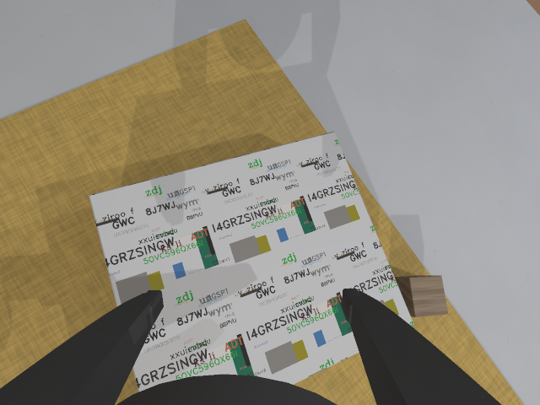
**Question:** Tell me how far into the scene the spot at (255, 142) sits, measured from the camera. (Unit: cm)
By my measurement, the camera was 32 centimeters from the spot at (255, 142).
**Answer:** 32 cm.

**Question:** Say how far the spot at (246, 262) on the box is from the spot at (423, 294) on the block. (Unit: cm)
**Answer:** 17.4 cm.

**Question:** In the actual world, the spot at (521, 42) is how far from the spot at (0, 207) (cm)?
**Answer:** 68.2 cm.

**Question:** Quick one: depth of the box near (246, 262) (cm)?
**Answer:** 22.4 cm.

